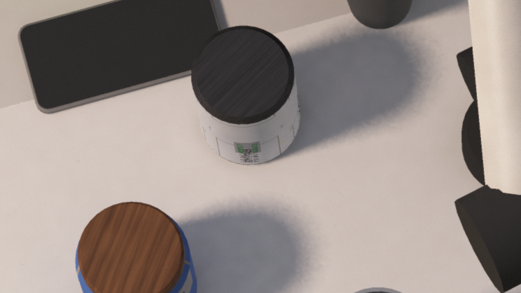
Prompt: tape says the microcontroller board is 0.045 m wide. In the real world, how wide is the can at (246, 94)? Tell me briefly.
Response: The can at (246, 94): about 0.07 m.

